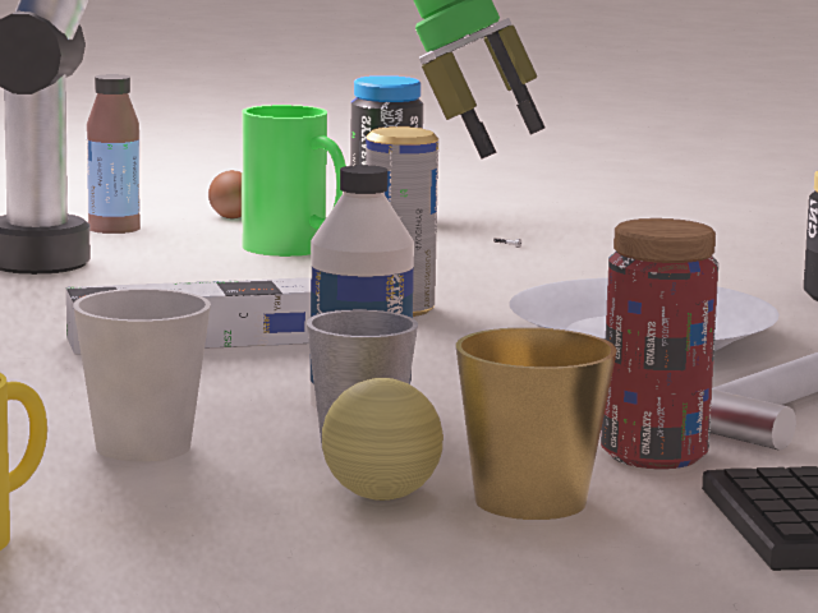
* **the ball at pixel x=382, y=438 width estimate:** 0.07 m
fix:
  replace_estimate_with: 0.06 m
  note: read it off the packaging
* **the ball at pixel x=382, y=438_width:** 0.06 m
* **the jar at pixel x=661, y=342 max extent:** 0.13 m
